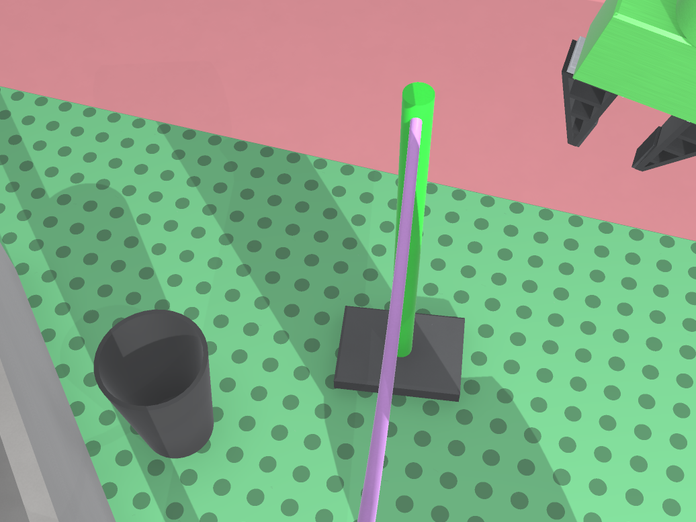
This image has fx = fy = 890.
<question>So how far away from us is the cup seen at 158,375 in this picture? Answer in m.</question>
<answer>0.596 m</answer>
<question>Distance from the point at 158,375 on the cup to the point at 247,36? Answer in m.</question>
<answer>1.632 m</answer>
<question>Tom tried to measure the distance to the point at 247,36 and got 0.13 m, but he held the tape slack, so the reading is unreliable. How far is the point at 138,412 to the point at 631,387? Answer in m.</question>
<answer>0.337 m</answer>
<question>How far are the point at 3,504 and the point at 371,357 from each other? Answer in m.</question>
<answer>0.261 m</answer>
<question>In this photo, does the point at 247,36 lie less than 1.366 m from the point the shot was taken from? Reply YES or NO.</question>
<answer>NO</answer>
